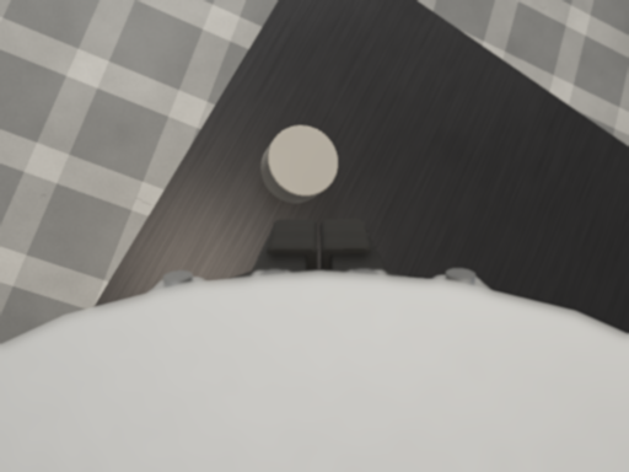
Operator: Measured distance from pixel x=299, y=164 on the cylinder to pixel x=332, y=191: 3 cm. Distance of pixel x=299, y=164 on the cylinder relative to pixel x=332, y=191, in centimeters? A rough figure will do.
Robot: Straight line: 3 cm.
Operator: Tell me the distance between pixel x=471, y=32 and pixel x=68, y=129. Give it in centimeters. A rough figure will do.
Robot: 21 cm
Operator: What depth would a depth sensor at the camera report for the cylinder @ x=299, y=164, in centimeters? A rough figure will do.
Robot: 26 cm from the camera.
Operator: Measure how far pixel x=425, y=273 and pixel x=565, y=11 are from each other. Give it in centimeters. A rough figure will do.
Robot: I get 18 cm.
